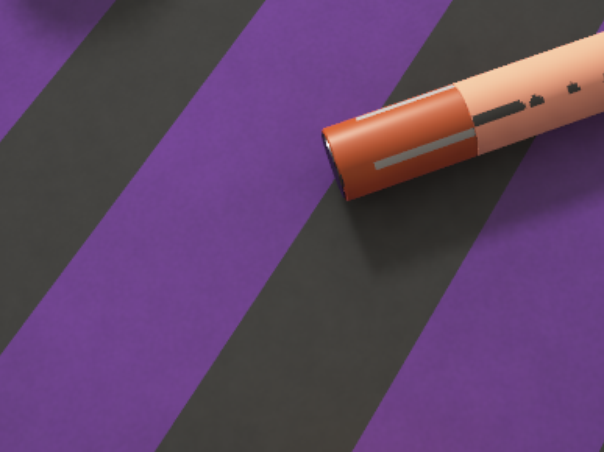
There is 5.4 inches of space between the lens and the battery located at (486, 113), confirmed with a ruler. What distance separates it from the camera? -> 5.4 inches.
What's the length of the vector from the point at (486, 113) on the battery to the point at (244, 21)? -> Approximately 2.1 inches.
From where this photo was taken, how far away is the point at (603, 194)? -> Approximately 5.6 inches.
